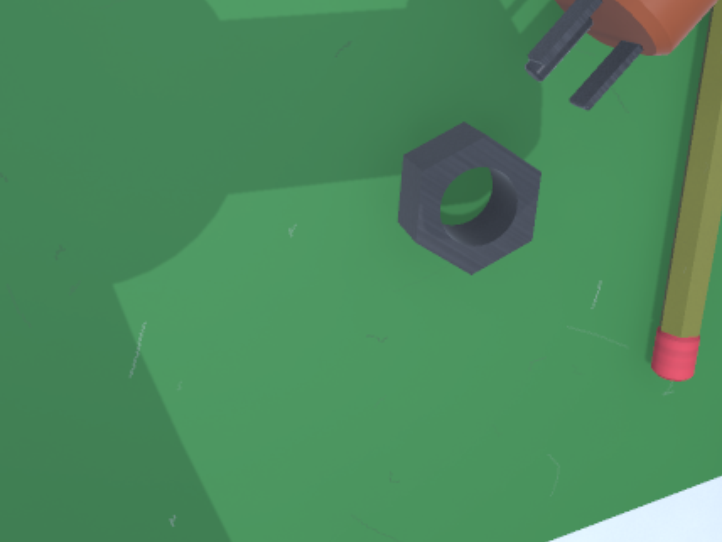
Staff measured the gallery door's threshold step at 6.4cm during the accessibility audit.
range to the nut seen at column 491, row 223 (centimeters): 17.6
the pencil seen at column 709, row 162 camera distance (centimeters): 18.1
